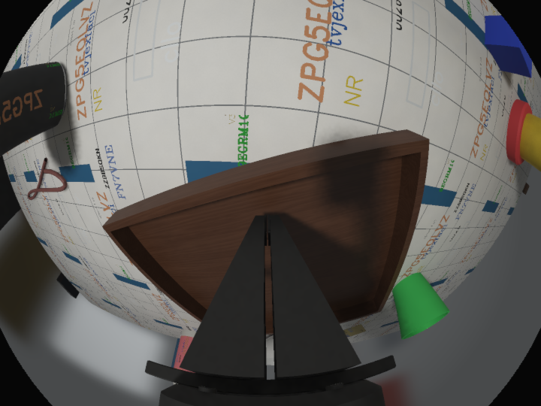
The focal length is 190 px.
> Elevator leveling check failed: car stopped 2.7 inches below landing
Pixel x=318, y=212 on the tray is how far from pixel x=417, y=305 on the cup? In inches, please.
7.7 inches
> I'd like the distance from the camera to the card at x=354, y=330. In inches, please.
12.3 inches
